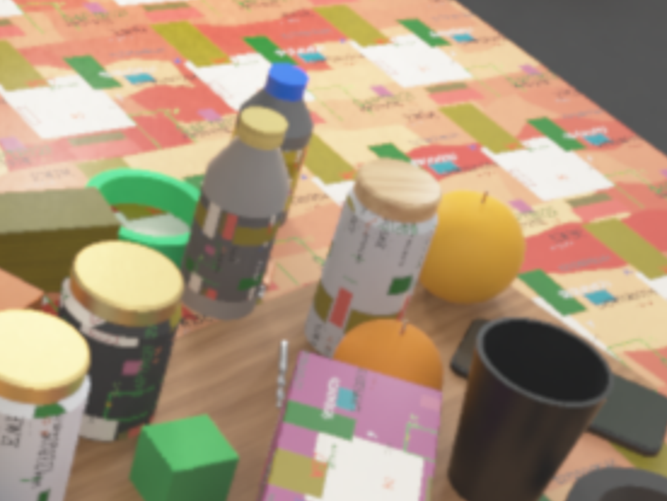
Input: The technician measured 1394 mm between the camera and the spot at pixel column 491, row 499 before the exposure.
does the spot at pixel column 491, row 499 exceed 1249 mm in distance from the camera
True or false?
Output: True.
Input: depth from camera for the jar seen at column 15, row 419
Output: 1159 mm.
